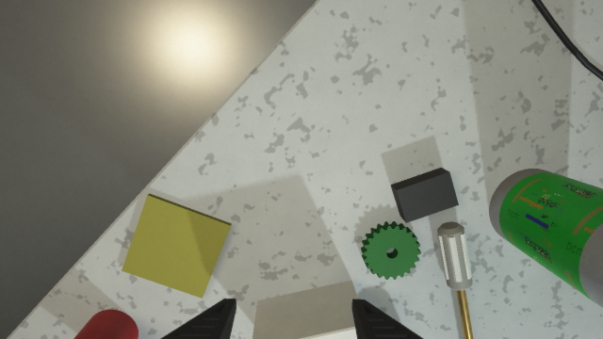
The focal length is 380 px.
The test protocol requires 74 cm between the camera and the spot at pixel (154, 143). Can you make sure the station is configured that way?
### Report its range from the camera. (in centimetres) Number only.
111.7

